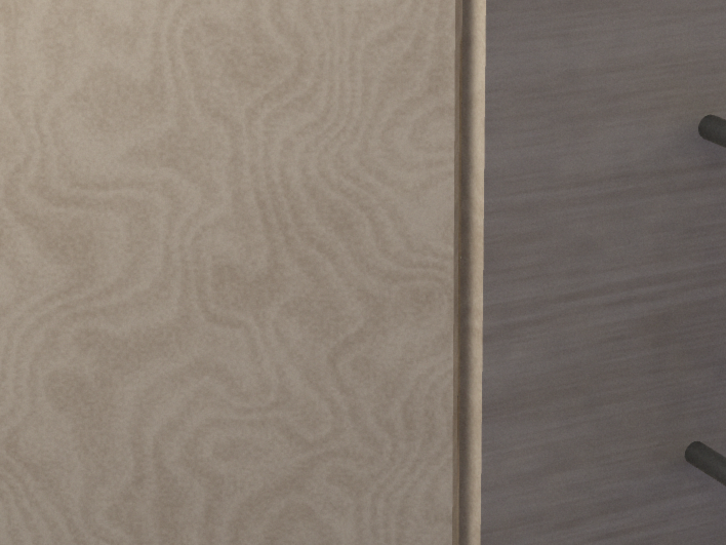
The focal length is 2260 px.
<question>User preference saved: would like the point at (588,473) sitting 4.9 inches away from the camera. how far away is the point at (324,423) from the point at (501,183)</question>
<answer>~3.8 inches.</answer>
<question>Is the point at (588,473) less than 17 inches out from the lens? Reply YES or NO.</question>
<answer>NO.</answer>
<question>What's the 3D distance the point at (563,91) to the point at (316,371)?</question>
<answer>~4.6 inches.</answer>
